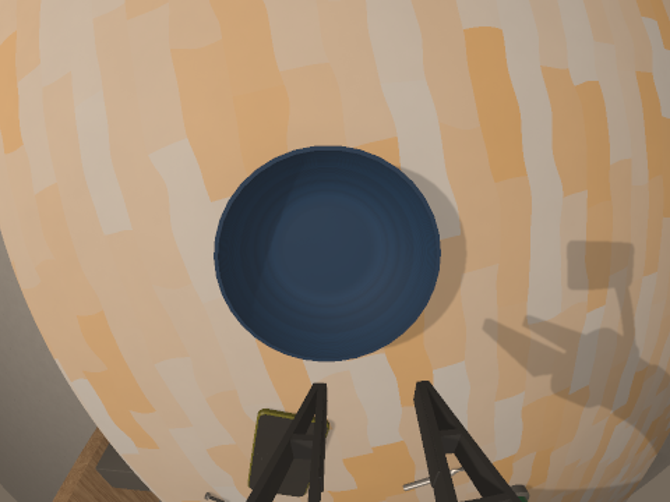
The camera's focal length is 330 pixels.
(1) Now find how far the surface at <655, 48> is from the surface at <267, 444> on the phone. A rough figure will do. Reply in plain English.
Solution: The distance from the surface at <267, 444> on the phone to the surface at <655, 48> is 0.63 metres.
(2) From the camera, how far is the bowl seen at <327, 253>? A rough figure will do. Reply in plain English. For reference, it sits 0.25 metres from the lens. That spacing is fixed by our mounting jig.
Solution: The camera sees the bowl seen at <327, 253> at a depth of 0.25 metres.
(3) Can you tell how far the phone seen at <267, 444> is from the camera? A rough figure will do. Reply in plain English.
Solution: The distance from the camera to the phone seen at <267, 444> is 0.3 metres.
